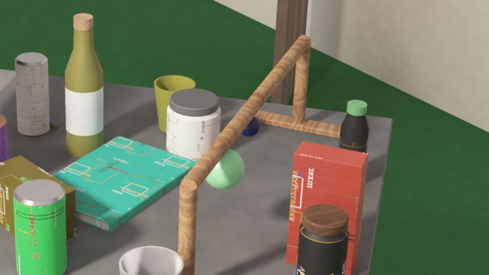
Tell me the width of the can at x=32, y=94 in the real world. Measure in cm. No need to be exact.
Approximately 5 centimetres.

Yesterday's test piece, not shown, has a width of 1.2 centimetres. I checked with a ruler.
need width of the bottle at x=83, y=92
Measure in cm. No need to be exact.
Approximately 6 centimetres.

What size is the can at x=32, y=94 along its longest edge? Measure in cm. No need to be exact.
Approximately 14 centimetres.

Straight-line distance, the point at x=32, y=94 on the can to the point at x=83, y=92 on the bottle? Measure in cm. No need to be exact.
Approximately 12 centimetres.

